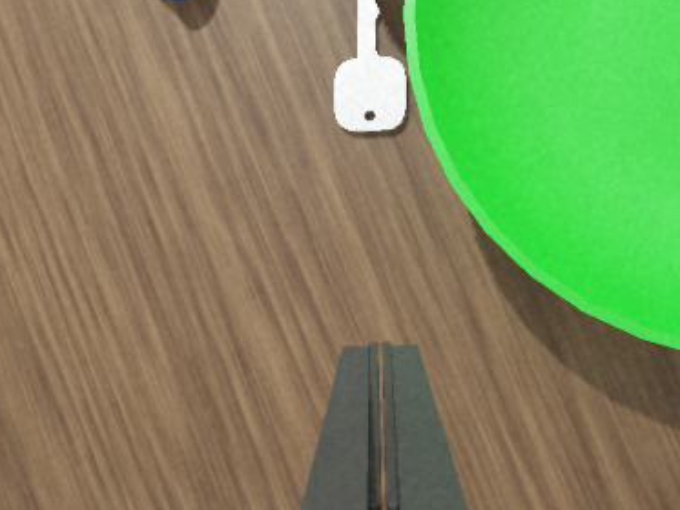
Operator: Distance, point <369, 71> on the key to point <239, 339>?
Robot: About 10.7 cm.
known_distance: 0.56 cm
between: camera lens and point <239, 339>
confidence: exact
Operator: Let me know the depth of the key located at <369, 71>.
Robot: About 19.6 cm.
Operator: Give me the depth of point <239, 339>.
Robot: That 0.56 cm doesn't fit this picture. I'd estimate 21.8 cm.
